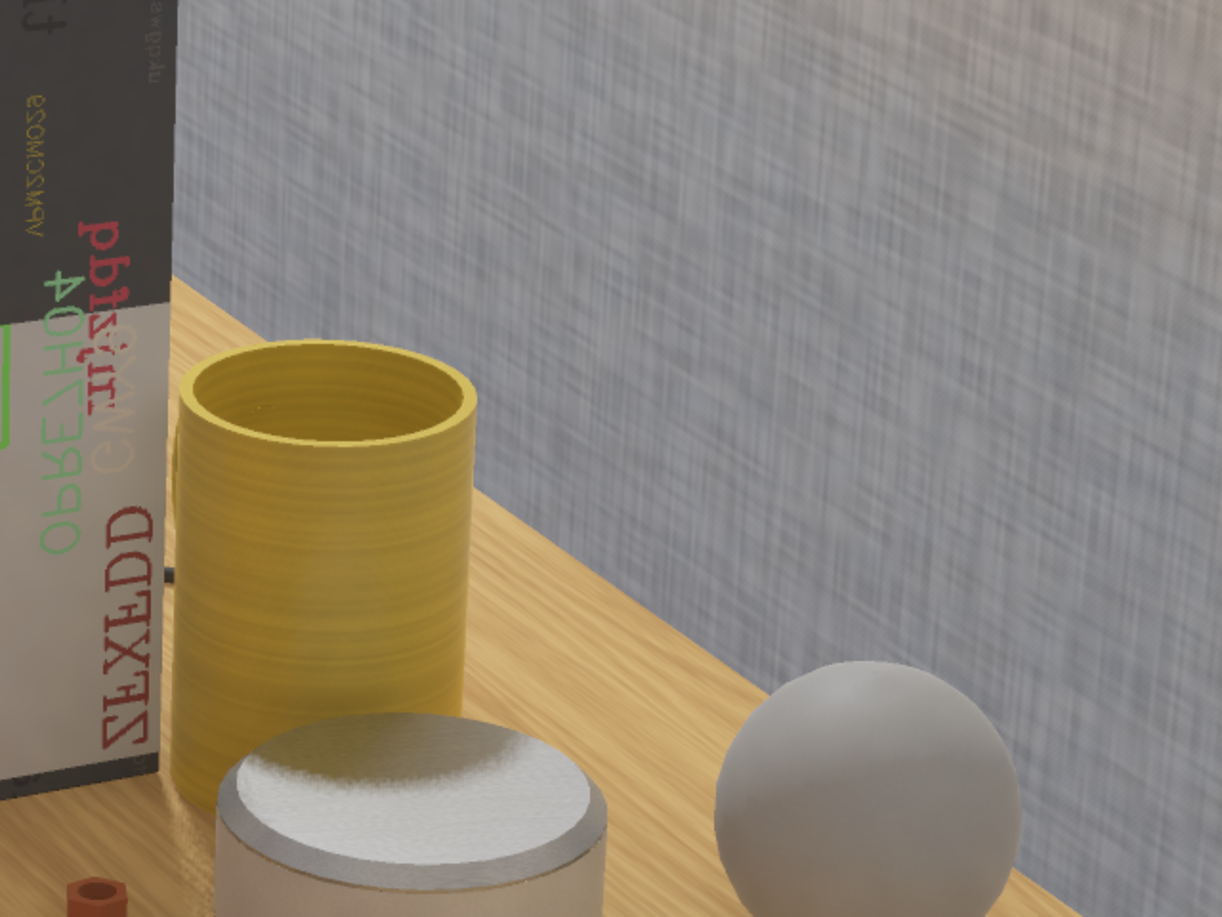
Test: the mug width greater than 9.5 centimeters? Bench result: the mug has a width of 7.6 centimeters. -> No
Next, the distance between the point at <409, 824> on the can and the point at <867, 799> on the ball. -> 11.2 centimeters
